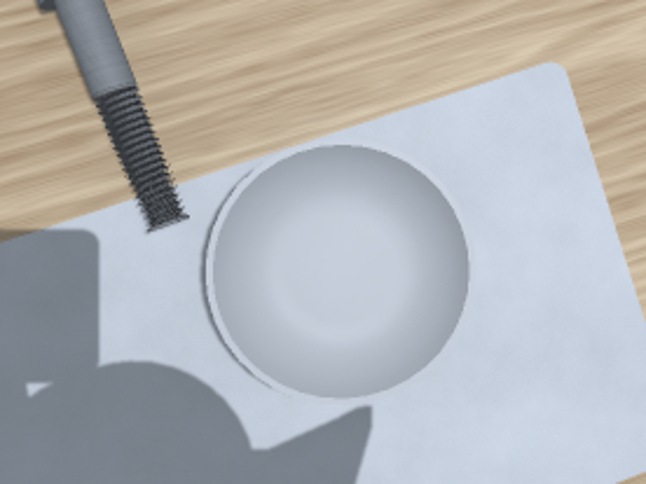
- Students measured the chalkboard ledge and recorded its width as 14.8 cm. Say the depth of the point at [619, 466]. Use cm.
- 45.4 cm
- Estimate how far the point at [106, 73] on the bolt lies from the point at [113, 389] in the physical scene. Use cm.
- 14.2 cm
